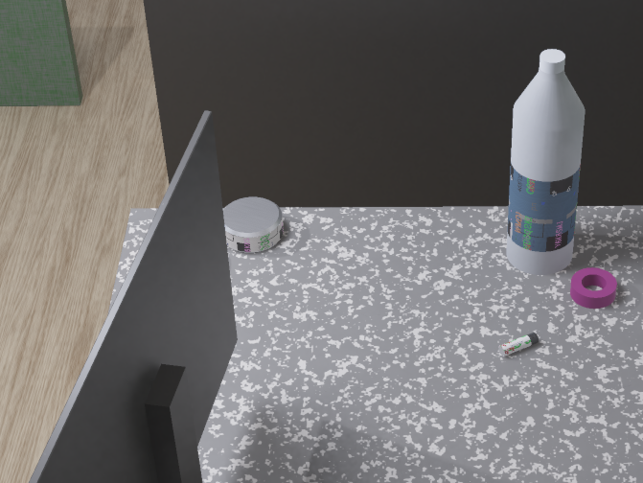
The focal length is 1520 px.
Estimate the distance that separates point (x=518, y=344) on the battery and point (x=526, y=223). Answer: 17 cm.
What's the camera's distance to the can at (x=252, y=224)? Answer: 204 cm.
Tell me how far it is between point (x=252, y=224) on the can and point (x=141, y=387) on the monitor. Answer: 62 cm.
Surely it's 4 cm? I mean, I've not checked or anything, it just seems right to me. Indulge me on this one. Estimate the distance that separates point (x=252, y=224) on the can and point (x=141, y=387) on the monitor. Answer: 62 cm.
